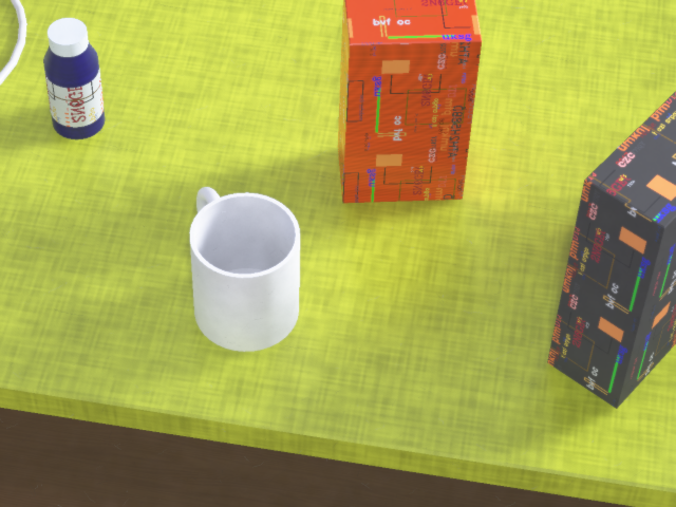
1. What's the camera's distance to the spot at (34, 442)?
2.09 m
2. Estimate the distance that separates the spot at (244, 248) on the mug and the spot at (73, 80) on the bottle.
0.2 m
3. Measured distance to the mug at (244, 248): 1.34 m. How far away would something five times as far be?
6.7 m
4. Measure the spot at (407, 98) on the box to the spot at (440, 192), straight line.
0.11 m
